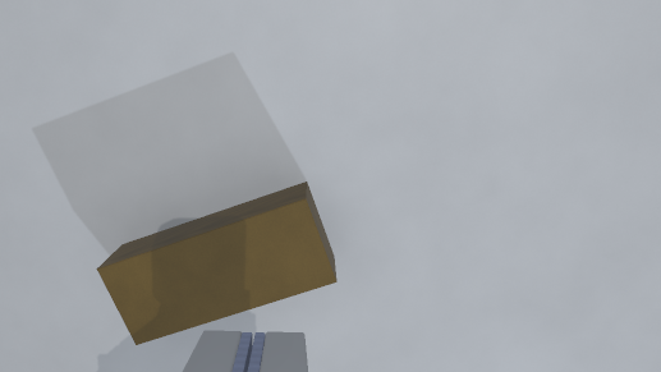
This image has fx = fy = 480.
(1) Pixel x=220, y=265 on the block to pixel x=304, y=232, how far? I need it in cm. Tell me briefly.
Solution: The segment joining pixel x=220, y=265 on the block and pixel x=304, y=232 has a length of 4.7 centimetres.
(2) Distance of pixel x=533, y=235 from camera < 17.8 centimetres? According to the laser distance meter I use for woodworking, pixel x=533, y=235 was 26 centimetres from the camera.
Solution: no
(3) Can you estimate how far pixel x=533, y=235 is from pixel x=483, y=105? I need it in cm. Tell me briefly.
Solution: The vector from pixel x=483, y=105 to pixel x=533, y=235 has a length of 7.5 centimetres.
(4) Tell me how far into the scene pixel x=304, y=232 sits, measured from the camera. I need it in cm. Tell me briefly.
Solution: Seen from the camera, pixel x=304, y=232 lies at a depth of 22.1 centimetres.
